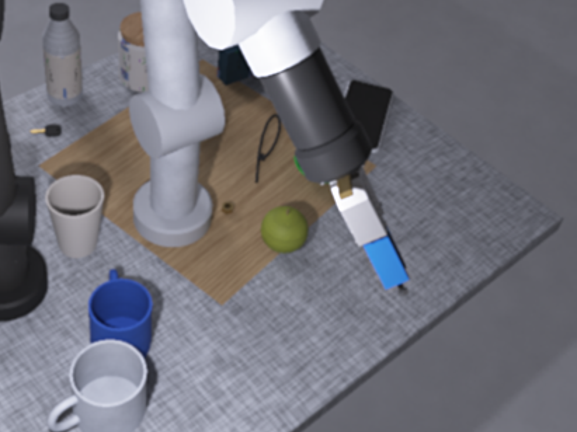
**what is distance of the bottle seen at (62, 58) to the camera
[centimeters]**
139

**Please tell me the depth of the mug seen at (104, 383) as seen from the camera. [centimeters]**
110.1

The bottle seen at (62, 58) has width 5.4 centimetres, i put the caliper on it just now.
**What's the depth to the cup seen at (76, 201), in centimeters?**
118.4

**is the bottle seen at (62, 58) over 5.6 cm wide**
Nope

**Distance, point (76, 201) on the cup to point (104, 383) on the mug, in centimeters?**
24.7

